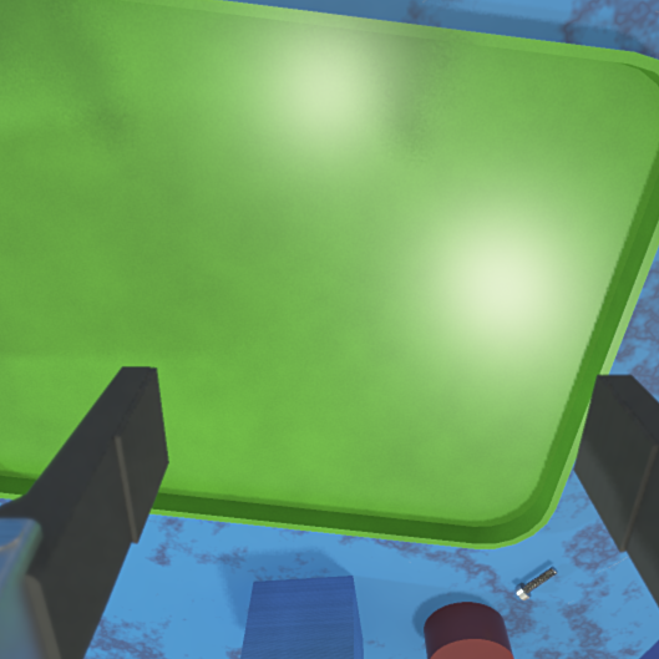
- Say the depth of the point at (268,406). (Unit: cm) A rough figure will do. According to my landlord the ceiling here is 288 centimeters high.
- 25 centimeters.
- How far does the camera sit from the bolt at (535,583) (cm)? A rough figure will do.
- 29 centimeters.
